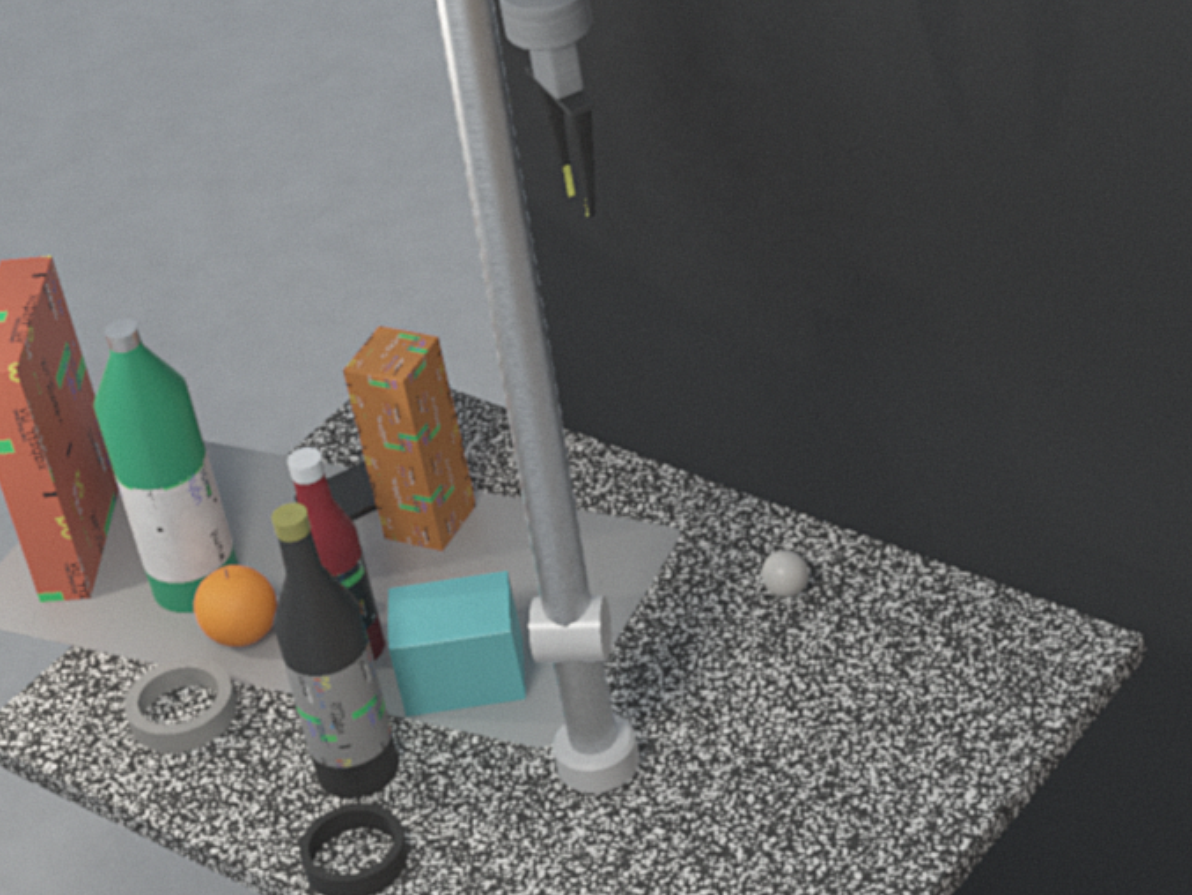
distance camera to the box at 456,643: 2.9 metres
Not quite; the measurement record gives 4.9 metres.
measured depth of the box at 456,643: 4.9 metres
